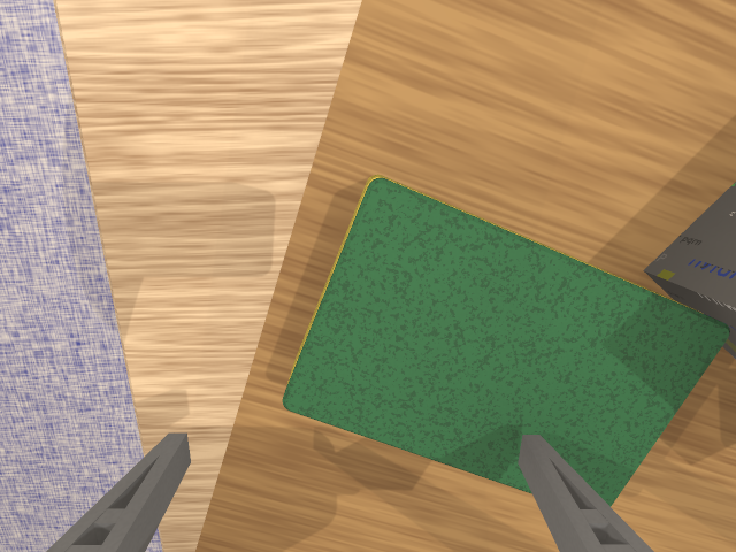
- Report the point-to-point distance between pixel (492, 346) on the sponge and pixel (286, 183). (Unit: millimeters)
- 72 mm
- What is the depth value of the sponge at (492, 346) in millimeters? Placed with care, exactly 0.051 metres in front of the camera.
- 51 mm
